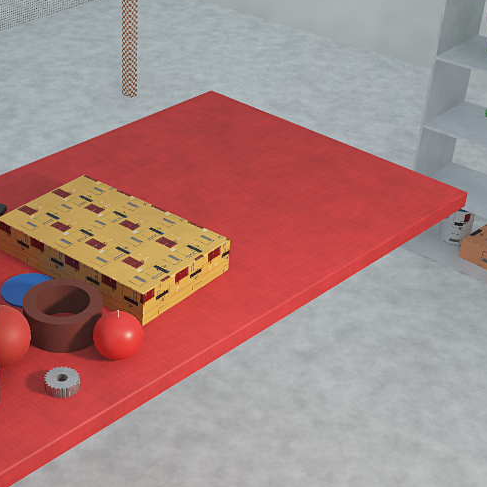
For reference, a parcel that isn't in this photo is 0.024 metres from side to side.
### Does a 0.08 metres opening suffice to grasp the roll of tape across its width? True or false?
False.

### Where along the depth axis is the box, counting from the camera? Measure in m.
1.45 metres.

